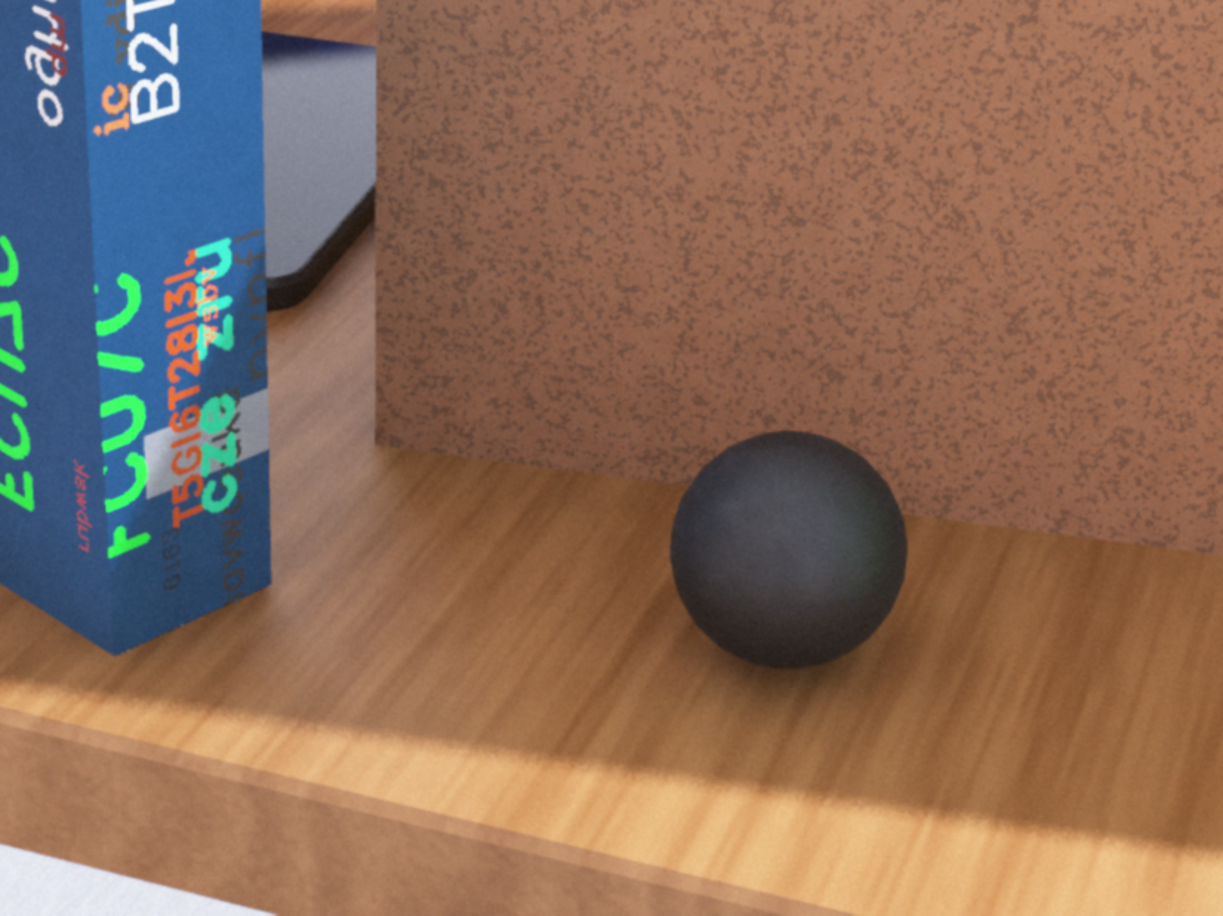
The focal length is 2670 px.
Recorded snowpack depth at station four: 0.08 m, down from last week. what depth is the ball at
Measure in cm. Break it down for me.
Physical span ~ 4.2 cm
Edges: (671, 549), (906, 549)
Span in pixels = 906 - 671 = 235 px
Distance = focal length * physical span / span in pixels = 2670 * 4.2 / 235 = 47.7 cm
